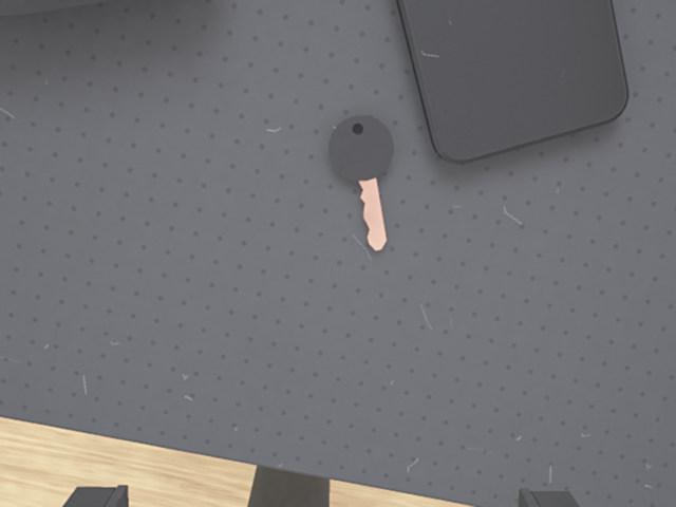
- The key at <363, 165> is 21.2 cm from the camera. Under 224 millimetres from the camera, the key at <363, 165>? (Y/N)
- Y.
